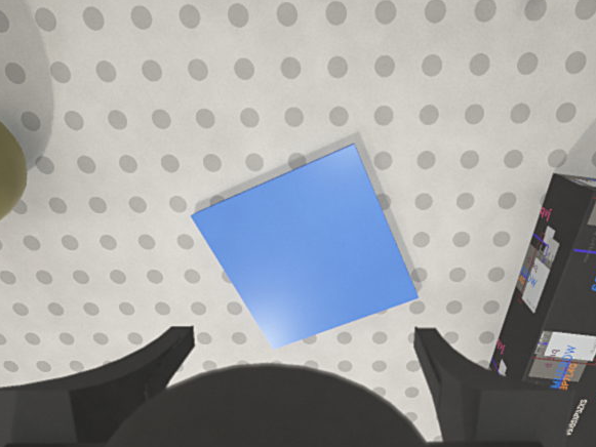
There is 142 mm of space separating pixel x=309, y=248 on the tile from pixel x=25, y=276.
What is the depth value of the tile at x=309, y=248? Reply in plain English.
The tile at x=309, y=248 is at a depth of 167 mm.
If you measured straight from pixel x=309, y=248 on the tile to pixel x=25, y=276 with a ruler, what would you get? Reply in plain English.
Going straight from pixel x=309, y=248 on the tile to pixel x=25, y=276 covers 142 mm.
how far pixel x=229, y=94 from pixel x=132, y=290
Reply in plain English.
A string stretched from pixel x=229, y=94 to pixel x=132, y=290 would measure 108 mm.
